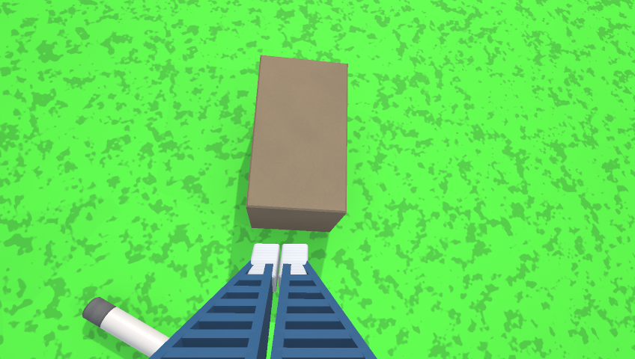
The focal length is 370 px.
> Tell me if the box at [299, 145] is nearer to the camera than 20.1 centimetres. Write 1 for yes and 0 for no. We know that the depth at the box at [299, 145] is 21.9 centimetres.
0
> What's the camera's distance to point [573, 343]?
It's 26.9 centimetres away.
